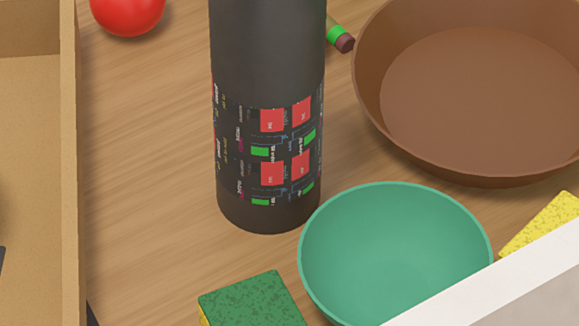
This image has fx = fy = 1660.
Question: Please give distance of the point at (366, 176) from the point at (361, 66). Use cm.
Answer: 10.1 cm

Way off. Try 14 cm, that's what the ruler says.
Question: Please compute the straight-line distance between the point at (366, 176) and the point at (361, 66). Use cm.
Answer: 14 cm

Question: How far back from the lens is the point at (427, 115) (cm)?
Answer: 200.5 cm

